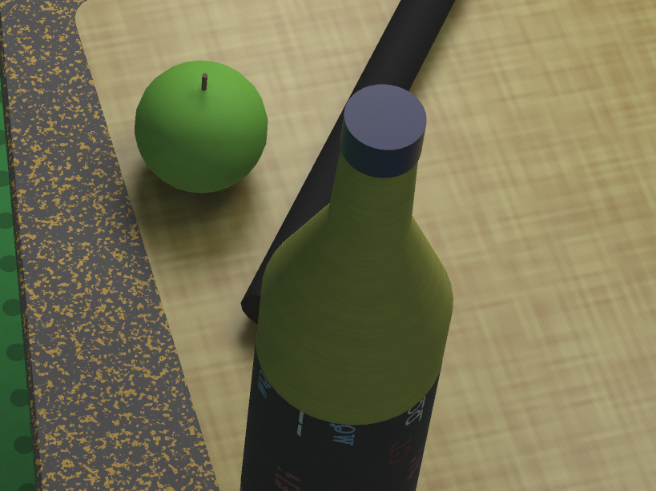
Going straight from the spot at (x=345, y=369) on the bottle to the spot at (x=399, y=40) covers 34.3 centimetres.
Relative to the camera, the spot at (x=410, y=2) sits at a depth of 142.4 centimetres.
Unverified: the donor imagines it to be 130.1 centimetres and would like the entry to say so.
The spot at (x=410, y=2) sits 142.4 centimetres from the camera.
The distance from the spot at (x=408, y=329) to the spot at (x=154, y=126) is 28.1 centimetres.
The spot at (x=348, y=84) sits 142.2 centimetres from the camera.
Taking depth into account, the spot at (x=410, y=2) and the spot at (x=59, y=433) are 29.4 centimetres apart.
